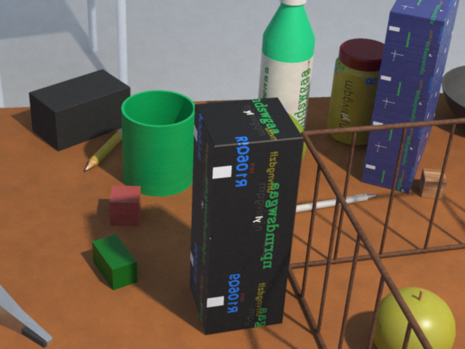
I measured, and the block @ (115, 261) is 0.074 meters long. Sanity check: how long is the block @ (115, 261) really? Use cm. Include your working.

Actual size ~ 7.4 cm (given)
Answer: 7.4 cm
